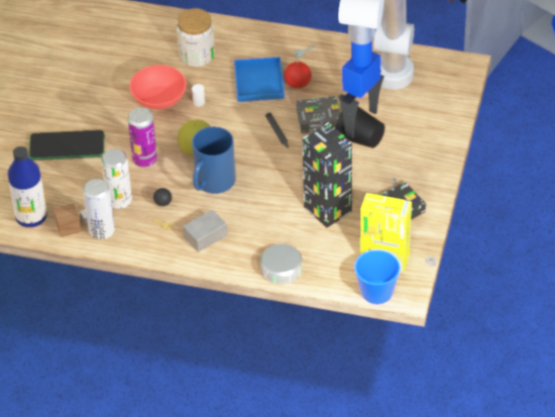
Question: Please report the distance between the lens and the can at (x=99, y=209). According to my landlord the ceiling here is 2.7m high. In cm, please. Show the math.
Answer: Real span ≈ 5.1 cm
Edges: (86, 210), (111, 207)
Span in pixels = √((111 - 86)² + (210 - 207)²) = 25 px
Focal length ≈ 2070 px
Distance from the camera = focal length · real span / span in pixels = 2070 · 5.1 / 25 = 422.3 cm
